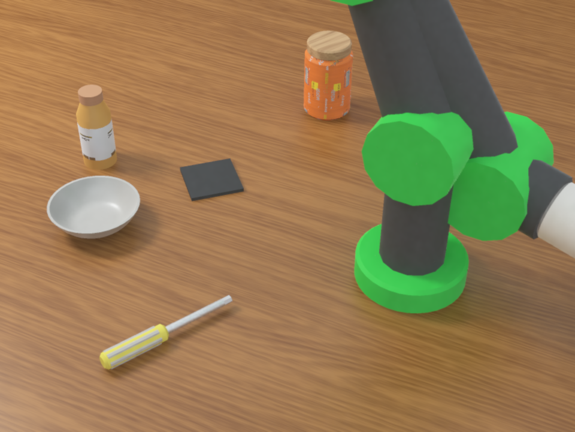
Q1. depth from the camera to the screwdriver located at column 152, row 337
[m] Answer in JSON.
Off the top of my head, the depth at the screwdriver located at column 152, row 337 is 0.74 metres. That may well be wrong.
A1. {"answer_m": 0.957}

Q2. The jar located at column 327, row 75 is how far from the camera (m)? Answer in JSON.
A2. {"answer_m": 1.249}

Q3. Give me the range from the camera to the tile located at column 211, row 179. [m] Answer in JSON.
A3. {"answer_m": 1.187}

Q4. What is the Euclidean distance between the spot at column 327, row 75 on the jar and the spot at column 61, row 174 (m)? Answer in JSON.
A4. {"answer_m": 0.38}

